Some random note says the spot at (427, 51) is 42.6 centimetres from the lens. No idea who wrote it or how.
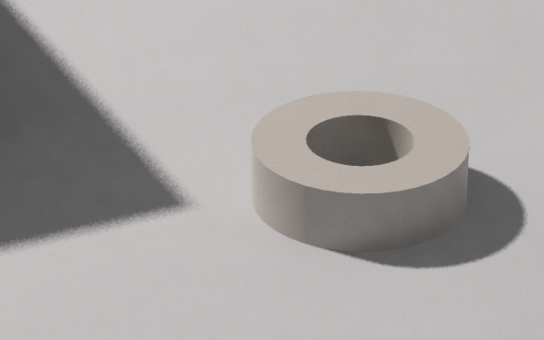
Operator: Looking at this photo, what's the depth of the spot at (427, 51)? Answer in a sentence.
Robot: The camera is separated from the spot at (427, 51) by 75.6 centimetres.
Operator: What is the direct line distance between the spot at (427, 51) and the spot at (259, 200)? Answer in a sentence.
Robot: A straight line from the spot at (427, 51) to the spot at (259, 200) would be 12.5 centimetres long.
